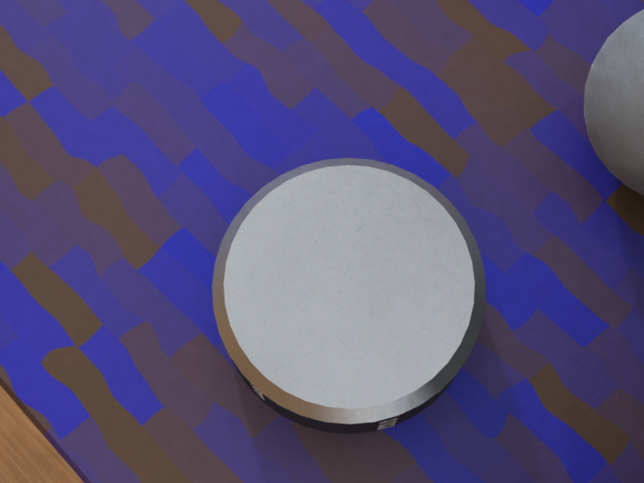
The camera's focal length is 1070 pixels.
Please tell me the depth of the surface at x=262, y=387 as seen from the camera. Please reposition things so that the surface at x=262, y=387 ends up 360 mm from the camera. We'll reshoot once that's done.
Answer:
Looks like 322 mm.
